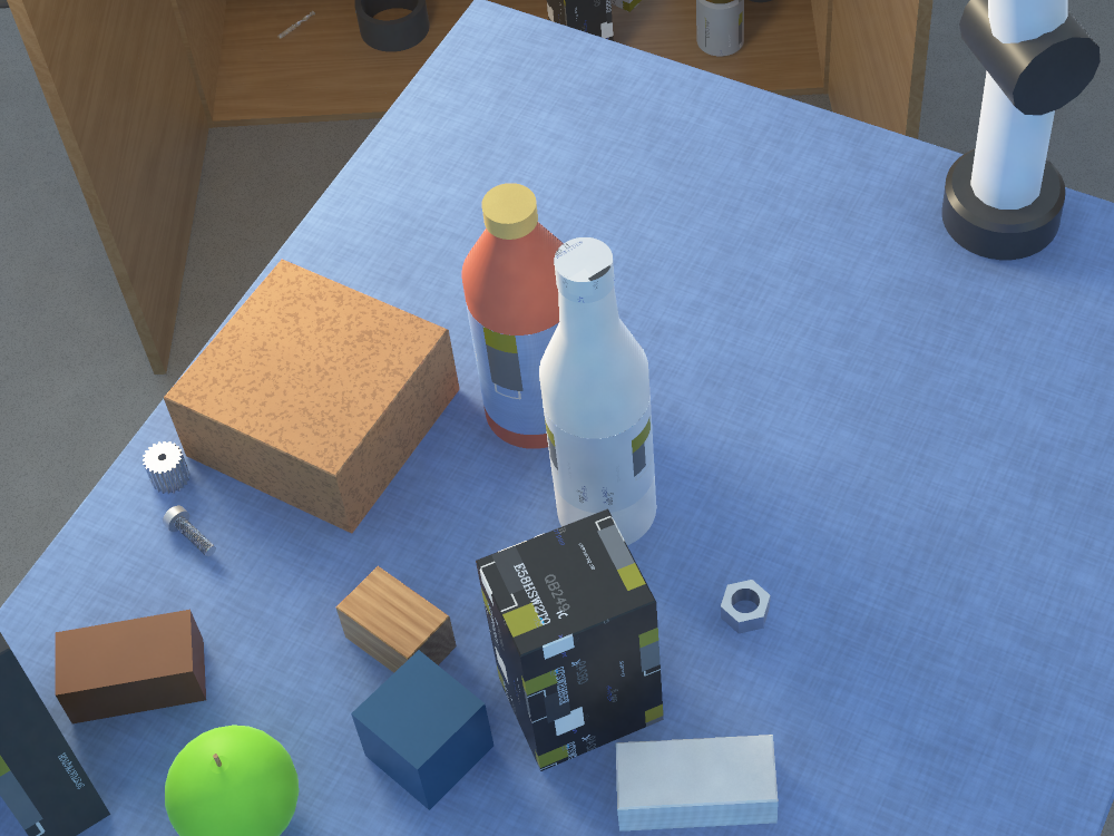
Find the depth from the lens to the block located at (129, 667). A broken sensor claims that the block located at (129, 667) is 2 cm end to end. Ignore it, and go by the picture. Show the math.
True size ≈ 8.0 cm
Edges: (55, 679), (203, 654)
Size in pixels = √((203 - 55)² + (679 - 654)²) = 150 px
Focal length ≈ 1960 px
Depth = focal length · true size / size in pixels = 1960 · 8.0 / 150 = 104.5 cm
